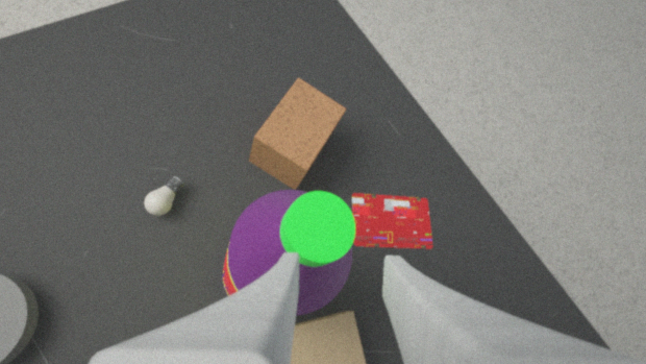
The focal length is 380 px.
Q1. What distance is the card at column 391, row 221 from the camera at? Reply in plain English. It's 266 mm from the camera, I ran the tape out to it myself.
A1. It's 266 mm away.

